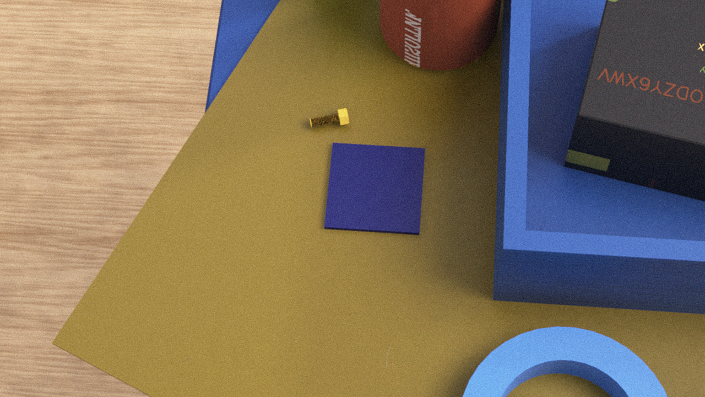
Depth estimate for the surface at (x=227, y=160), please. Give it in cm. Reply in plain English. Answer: Looks like 75.7cm.
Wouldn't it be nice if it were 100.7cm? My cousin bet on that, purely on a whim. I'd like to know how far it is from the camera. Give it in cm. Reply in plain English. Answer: It's 75.7cm away.
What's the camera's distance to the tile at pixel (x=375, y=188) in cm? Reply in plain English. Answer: 74.3cm from the camera.
